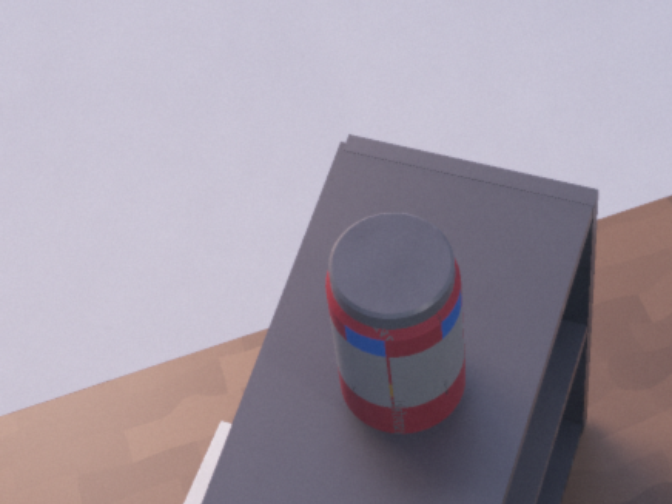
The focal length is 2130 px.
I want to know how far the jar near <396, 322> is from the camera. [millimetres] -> 1129 mm
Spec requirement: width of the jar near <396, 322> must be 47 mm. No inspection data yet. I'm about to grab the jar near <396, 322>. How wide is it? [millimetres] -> 71 mm
